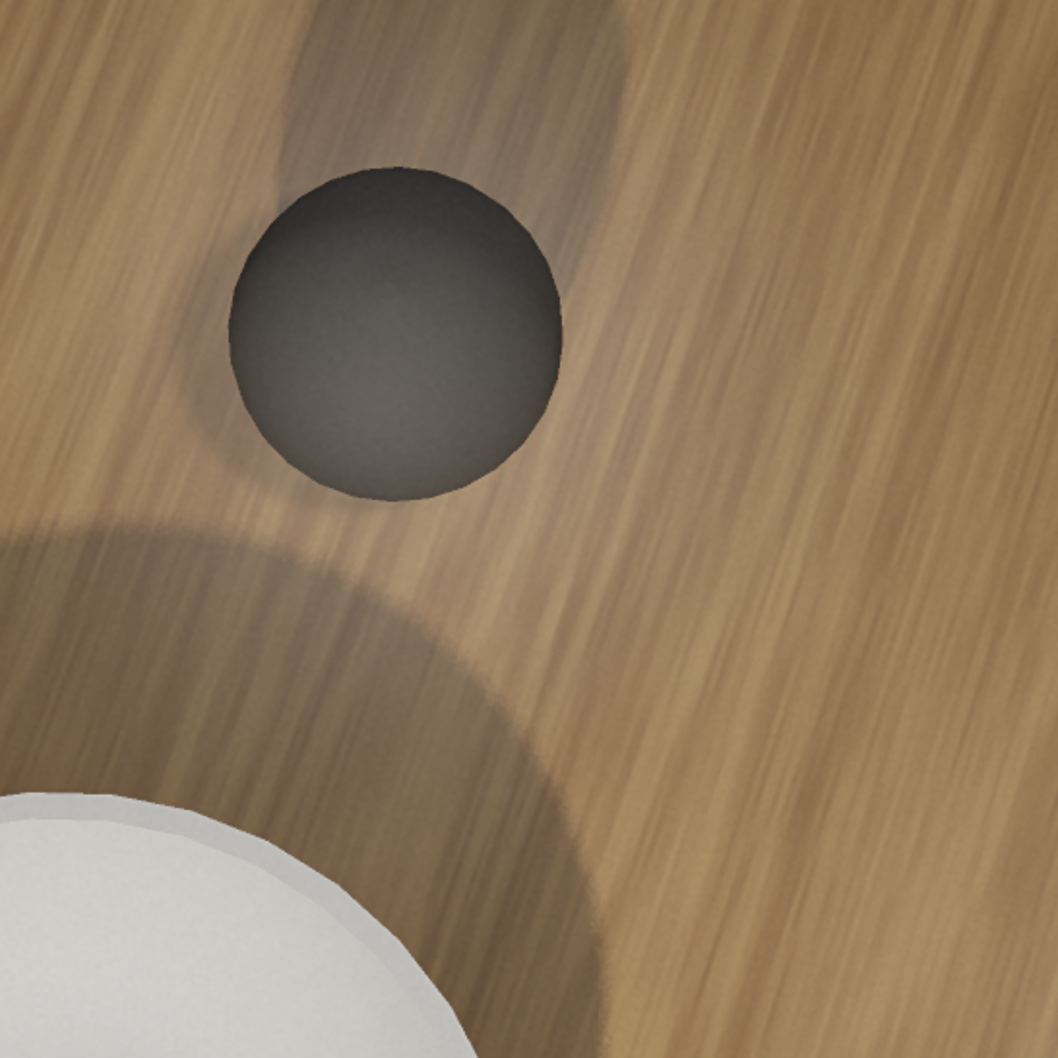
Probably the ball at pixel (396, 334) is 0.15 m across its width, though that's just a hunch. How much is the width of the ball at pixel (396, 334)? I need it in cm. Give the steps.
Distance ≈ 43.1 cm
Endpoints: (278, 452), (514, 217)
Span in the image = sqrt((514 - 278)^2 + (452 - 217)^2) = 333 px
Focal length ≈ 3690 px
Real span = distance * span in the image / focal length = 43.1 * 333 / 3690 = 3.9 cm
